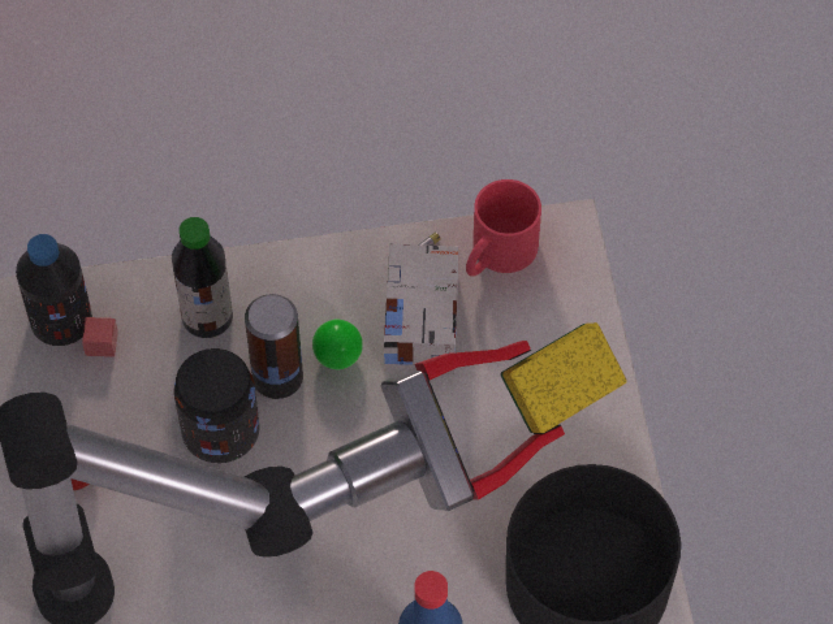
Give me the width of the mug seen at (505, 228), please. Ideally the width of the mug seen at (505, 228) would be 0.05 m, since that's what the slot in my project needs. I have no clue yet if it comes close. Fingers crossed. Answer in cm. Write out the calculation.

Distance ~ 251.0 cm
Edges: (474, 225), (540, 234)
Size in pixels = sqrt((540 - 474)**2 + (234 - 225)**2) = 67 px
Focal length ~ 2380 px
Real size = distance * size in pixels / focal length = 251.0 * 67 / 2380 = 7.1 cm
